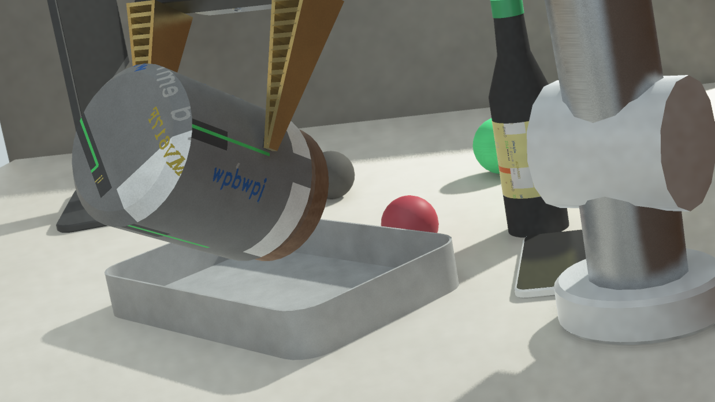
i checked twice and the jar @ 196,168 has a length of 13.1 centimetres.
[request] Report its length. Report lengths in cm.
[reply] 13.1 centimetres
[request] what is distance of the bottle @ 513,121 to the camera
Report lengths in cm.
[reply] 127 centimetres
